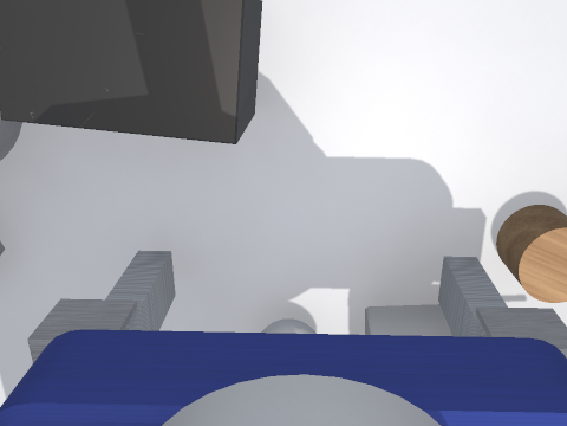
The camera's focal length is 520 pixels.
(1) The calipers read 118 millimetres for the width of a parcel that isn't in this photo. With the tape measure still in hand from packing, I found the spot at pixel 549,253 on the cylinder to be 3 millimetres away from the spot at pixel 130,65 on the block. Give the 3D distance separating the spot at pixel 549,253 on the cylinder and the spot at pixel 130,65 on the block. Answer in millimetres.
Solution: Roughly 135 millimetres. The 3 millimetres figure must have the wrong number or unit.
